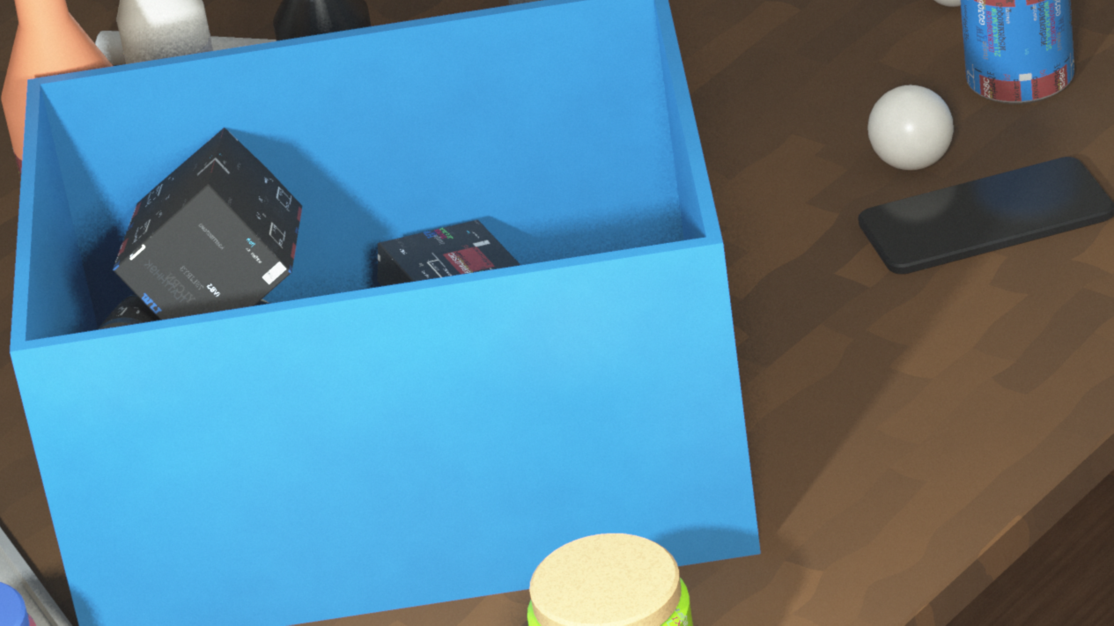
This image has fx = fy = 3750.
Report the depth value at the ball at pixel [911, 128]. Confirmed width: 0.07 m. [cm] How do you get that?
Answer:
Actual size: about 7.0 cm (your figure)
Opposite edges: (868, 127), (952, 127)
Size in pixels = 952 - 868 = 84 px
Depth = focal length * actual size / size in pixels = 3750 * 7.0 / 84 = 312.5 cm
